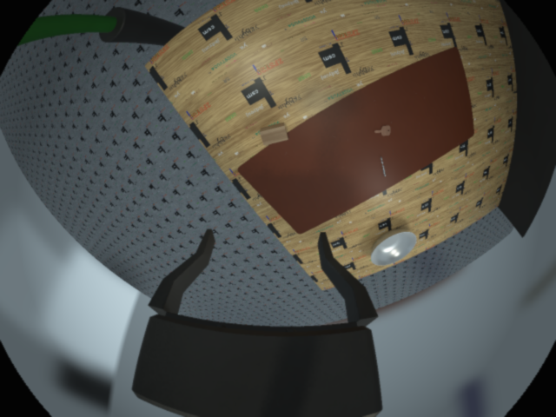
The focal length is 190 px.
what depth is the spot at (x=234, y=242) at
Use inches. 79.1
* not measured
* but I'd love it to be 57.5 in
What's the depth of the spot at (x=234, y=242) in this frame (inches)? 79.1
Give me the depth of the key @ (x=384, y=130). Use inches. 14.2
